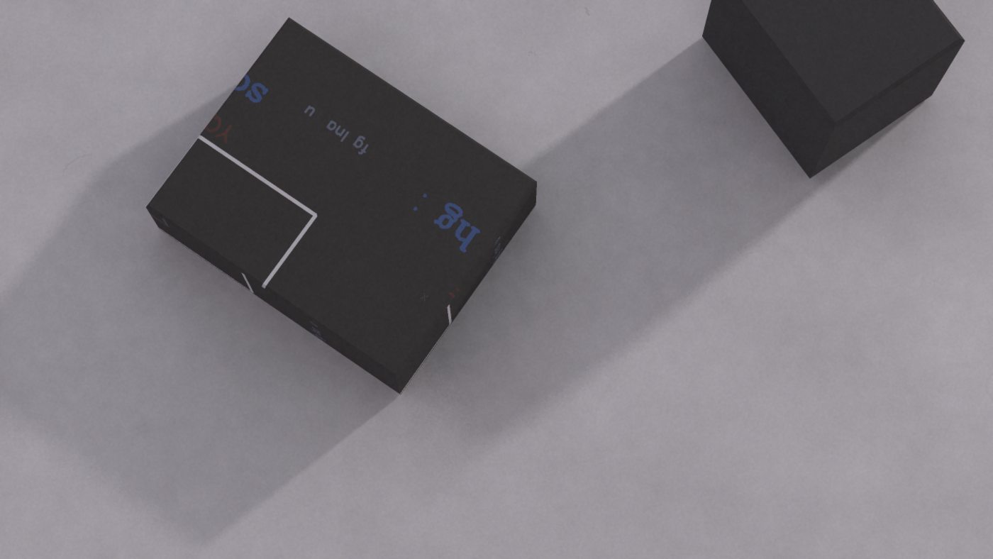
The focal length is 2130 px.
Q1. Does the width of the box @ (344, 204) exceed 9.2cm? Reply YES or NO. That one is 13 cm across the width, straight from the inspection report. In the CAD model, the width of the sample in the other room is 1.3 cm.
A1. YES.

